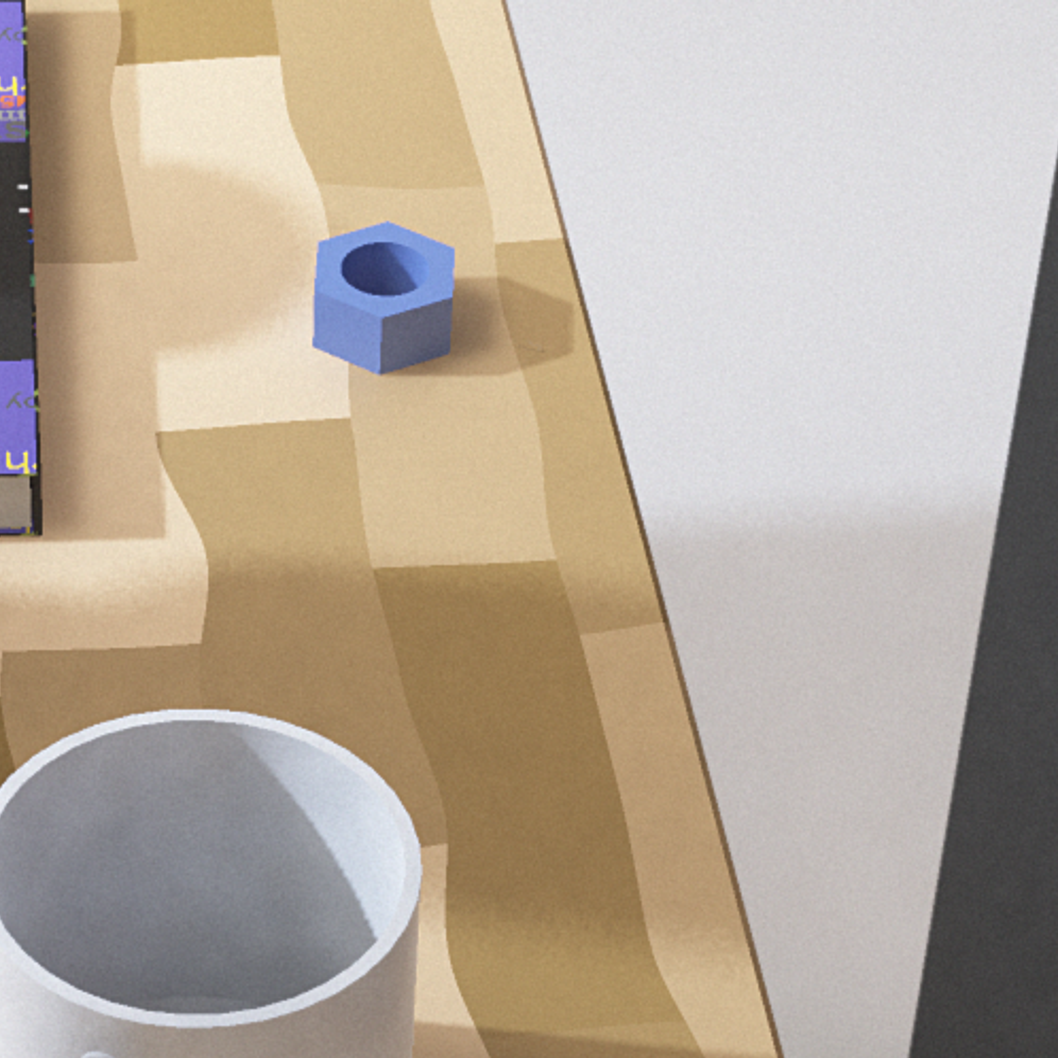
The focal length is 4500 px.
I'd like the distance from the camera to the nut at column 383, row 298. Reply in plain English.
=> The nut at column 383, row 298 sits about 103.7 centimetres away.
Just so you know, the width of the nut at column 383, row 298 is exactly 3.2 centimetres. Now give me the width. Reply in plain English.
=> From what you told me, 3.2 centimetres.
